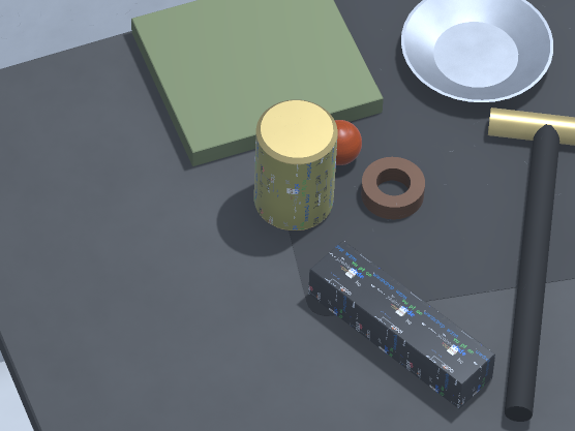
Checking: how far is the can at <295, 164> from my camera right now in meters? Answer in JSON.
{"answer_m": 3.06}
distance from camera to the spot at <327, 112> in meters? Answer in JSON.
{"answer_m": 3.09}
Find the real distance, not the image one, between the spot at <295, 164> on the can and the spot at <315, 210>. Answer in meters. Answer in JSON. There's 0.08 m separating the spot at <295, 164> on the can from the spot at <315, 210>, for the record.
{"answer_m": 0.08}
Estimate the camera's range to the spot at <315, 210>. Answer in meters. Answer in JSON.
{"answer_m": 3.15}
